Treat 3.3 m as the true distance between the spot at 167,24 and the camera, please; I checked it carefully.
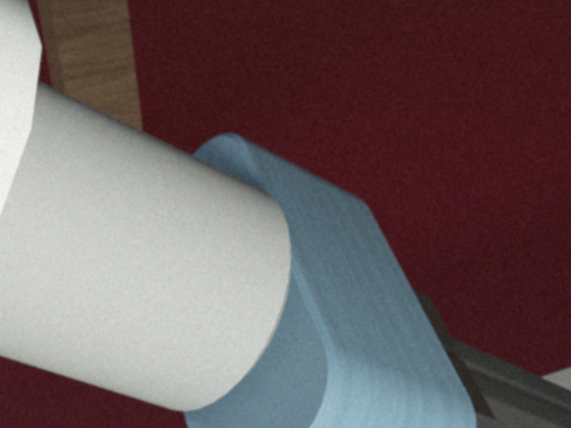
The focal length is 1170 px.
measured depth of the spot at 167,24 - 3.3 m
